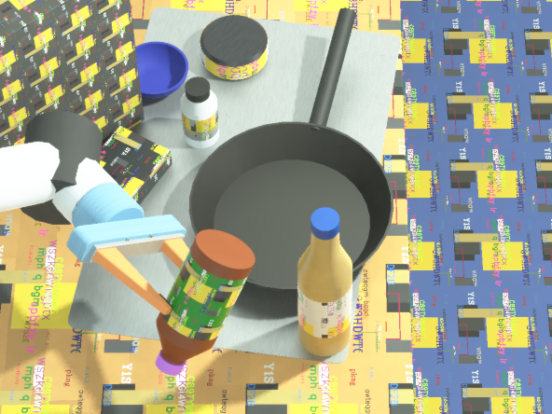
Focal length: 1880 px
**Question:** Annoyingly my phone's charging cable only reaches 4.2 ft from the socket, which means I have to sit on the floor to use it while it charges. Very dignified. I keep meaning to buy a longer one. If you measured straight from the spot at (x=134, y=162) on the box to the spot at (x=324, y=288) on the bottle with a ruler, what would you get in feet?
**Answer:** about 1.2 ft

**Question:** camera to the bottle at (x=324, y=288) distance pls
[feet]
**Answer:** about 6.6 ft

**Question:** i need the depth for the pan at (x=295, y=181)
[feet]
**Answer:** about 7.5 ft

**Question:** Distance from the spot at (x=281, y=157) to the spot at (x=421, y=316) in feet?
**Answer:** about 3.4 ft

